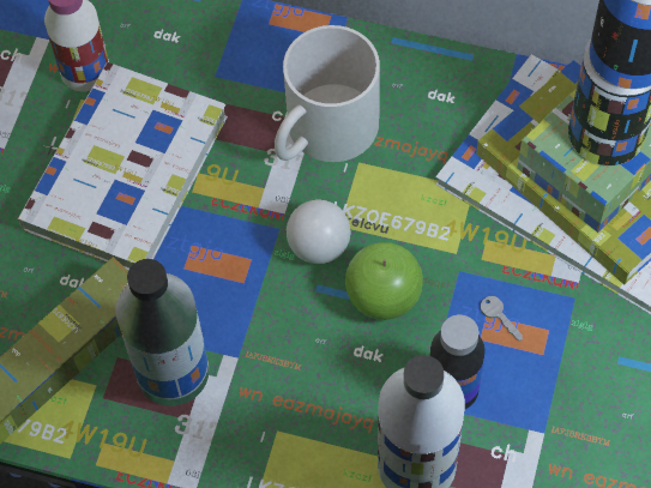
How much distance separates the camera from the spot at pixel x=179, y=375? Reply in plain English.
The distance between the lens and the spot at pixel x=179, y=375 is 1.38 m.

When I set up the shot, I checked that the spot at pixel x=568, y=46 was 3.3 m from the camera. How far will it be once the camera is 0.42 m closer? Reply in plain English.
It works out to 2.88 m.

